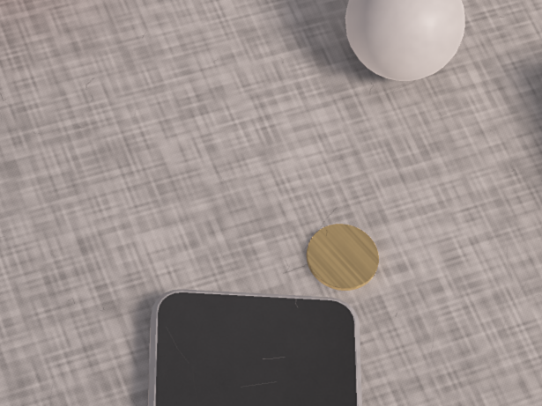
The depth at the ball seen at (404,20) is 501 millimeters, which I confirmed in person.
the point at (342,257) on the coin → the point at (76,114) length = 82 millimeters.
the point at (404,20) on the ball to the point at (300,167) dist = 49 millimeters.
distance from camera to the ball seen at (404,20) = 501 millimeters.
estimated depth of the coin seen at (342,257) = 496 millimeters.
